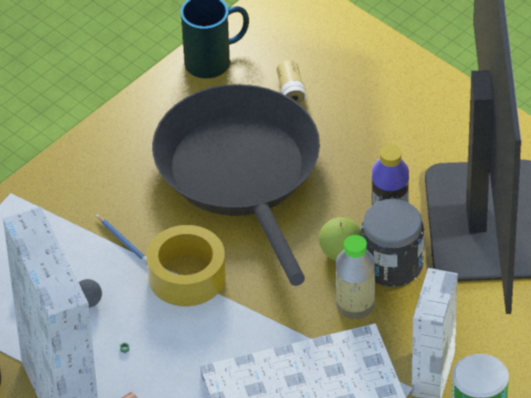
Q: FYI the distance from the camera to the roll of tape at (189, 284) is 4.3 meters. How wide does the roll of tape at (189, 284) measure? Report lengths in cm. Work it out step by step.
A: Depth ≈ 430.0 cm (given)
Edges: (148, 267), (224, 263)
Span in the image = √((224 - 148)² + (267 - 263)²) = 76 px
Focal length ≈ 3150 px
Real span = depth · span in the image / focal length = 430.0 · 76 / 3150 = 10.4 cm
